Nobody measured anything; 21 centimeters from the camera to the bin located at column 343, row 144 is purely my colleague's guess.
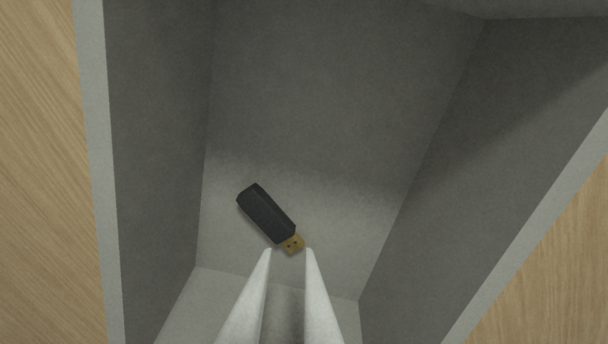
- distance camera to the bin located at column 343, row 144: 16.4 centimeters
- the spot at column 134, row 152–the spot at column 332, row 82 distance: 9.5 centimeters
